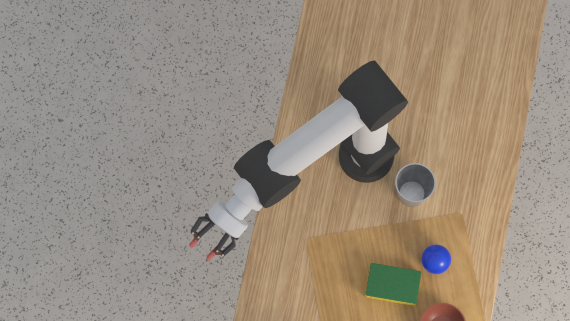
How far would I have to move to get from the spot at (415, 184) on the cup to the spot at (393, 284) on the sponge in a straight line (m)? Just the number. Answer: 0.24
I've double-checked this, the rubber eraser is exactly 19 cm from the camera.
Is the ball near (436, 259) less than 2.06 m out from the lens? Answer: no
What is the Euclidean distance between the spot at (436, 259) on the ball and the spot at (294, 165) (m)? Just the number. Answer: 0.47
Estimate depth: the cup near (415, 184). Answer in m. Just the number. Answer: 3.44
